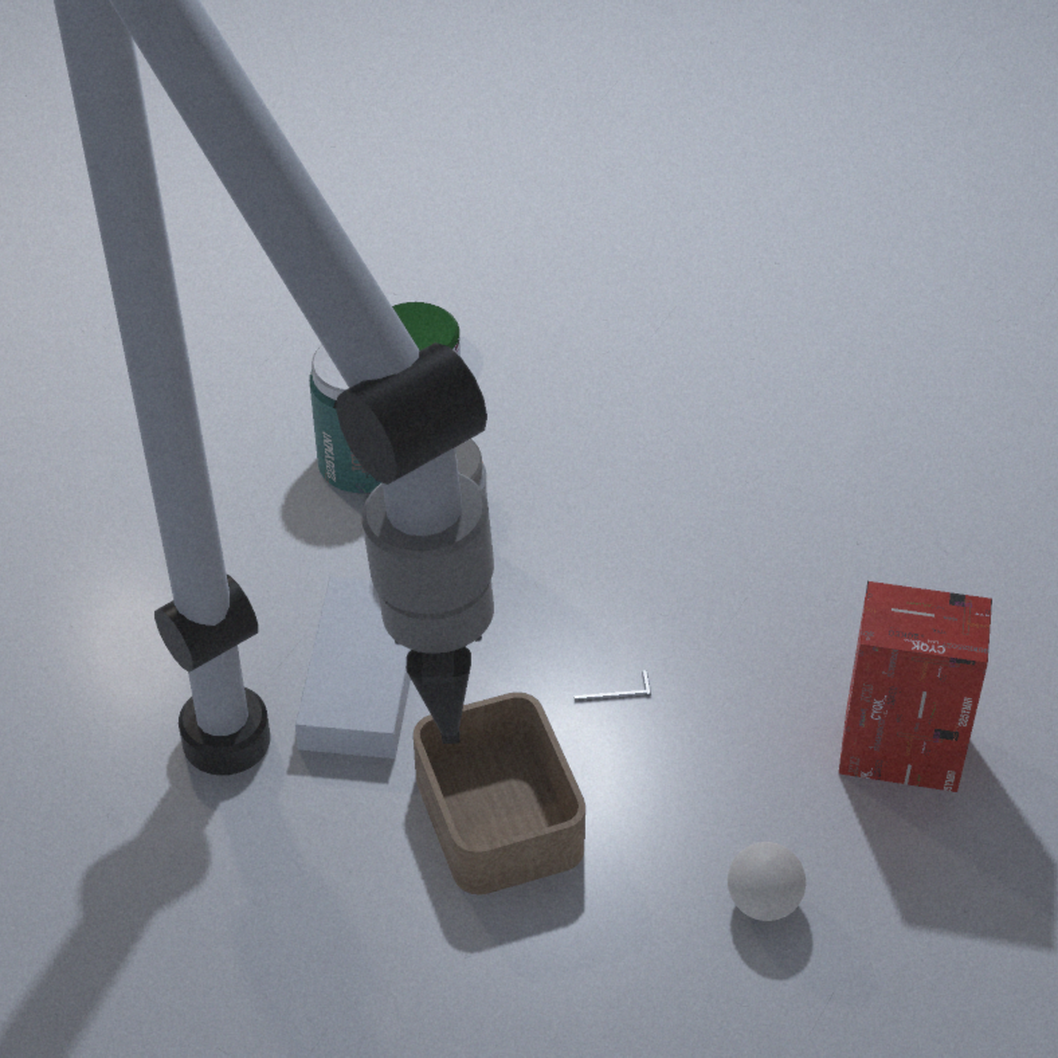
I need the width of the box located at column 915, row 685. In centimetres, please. 9 cm
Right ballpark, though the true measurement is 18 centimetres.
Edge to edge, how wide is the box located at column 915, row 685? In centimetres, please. 18 cm
